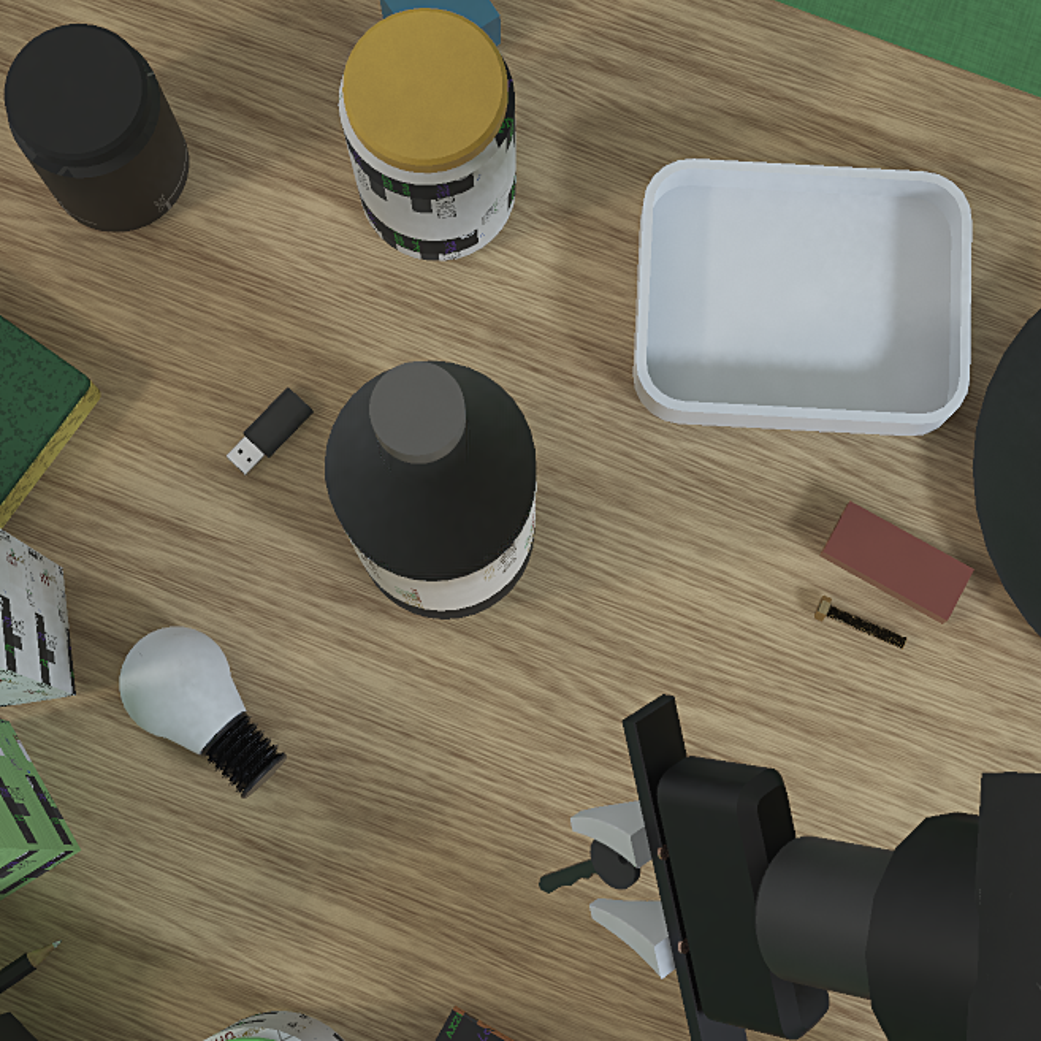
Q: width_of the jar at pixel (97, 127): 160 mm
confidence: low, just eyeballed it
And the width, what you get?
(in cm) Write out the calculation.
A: Depth ≈ 101.5 cm
Opposite edges: (30, 161), (164, 94)
Apparent span = √((164 - 30)² + (161 - 94)²) = 150 px
Focal length ≈ 2500 px
True span = depth · apparent span / focal length = 101.5 · 150 / 2500 = 6.1 cm
